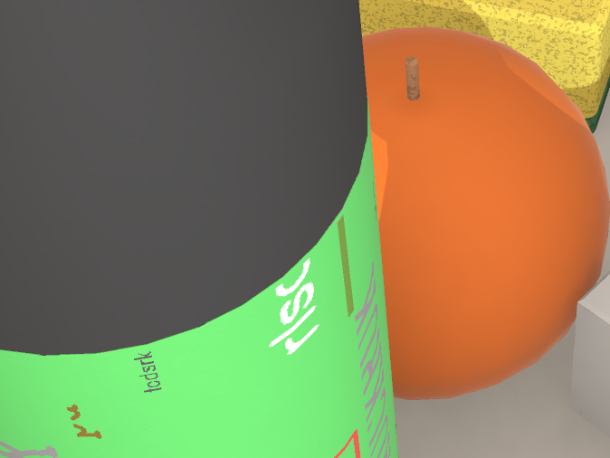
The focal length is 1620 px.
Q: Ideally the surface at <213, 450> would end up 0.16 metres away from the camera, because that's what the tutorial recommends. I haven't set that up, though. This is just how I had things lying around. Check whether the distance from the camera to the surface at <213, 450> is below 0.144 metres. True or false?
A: False.
